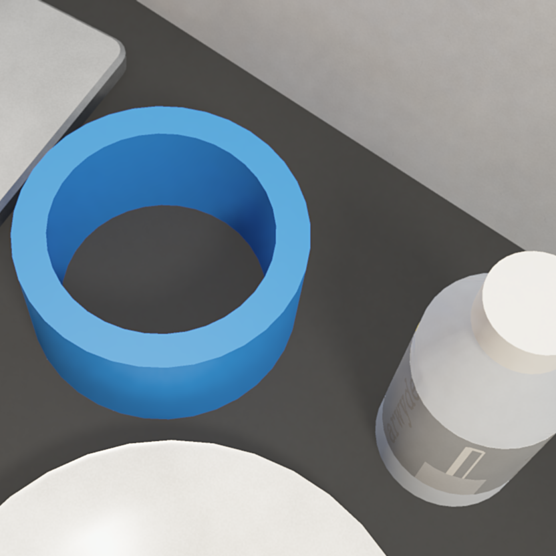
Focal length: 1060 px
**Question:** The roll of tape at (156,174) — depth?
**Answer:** Close to 0.39 meters.

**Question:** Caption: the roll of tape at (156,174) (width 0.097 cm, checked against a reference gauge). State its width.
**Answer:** About 0.097 meters, going by the photo. Is 0.097 cm a typo?

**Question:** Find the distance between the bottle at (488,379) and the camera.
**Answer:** Somewhere near 0.287 meters.

